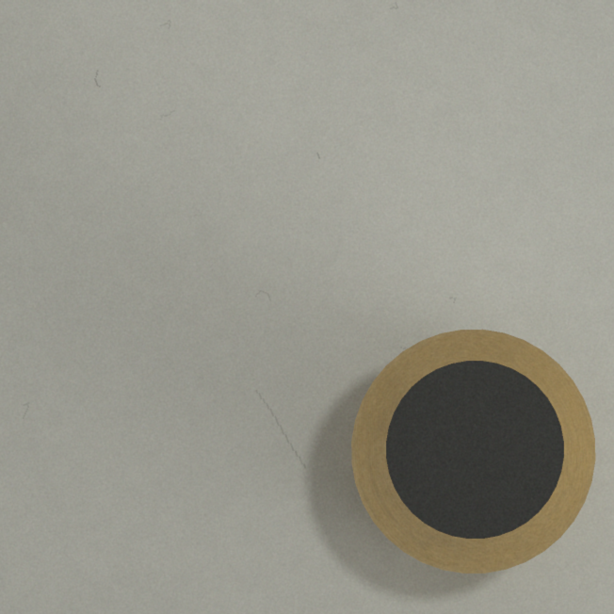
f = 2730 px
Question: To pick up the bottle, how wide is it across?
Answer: 4.4 centimetres

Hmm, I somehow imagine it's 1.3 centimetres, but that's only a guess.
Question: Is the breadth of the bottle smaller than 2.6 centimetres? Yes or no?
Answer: No

